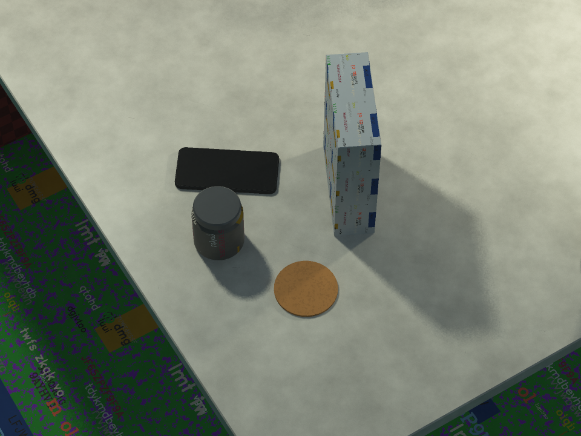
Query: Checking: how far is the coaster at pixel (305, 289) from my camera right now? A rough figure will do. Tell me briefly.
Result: Depth: 2.4 m.
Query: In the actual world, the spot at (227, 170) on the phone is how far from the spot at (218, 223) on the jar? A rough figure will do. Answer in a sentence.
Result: It's about 0.2 m.
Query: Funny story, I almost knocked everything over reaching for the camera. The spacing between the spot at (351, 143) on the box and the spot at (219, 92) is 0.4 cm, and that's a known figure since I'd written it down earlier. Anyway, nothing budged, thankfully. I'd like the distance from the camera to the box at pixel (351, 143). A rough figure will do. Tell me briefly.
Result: Roughly 2.3 m from the viewpoint.
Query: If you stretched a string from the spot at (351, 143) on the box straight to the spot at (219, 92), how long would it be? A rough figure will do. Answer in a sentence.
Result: About 0.4 m, going by the photo. Is 0.4 cm a typo?
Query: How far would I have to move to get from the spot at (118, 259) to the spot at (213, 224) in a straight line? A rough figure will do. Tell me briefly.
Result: Close to 0.2 m.
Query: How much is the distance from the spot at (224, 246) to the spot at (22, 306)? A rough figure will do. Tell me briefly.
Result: 1 m or so.
